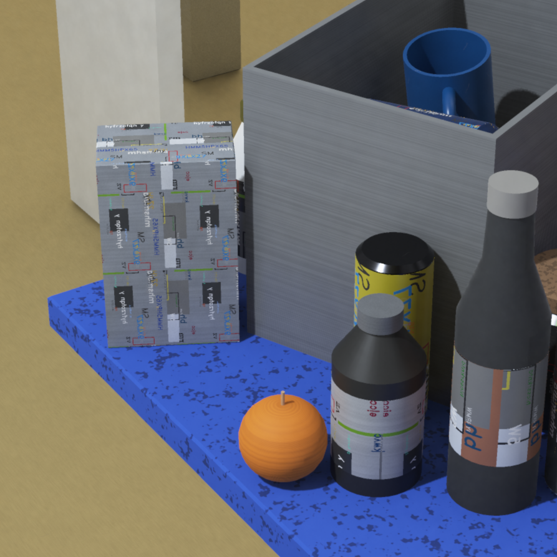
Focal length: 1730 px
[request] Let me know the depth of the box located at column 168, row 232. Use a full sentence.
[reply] The box located at column 168, row 232 sits 125.8 cm from the camera.
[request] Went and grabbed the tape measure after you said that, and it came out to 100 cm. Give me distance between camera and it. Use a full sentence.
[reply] Relative to the camera, the box located at column 168, row 232 sits at a depth of 100 cm.
